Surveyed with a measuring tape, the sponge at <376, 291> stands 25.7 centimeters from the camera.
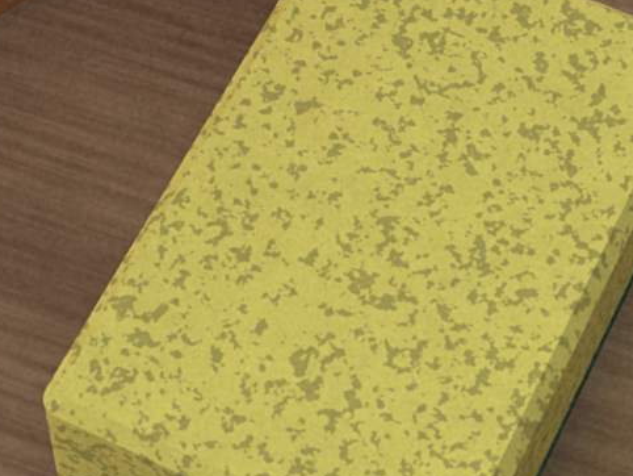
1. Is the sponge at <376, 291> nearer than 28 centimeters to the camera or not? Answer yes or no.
Yes
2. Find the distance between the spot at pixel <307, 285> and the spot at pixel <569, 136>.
3.5 centimeters
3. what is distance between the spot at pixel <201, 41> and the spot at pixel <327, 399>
7.6 centimeters
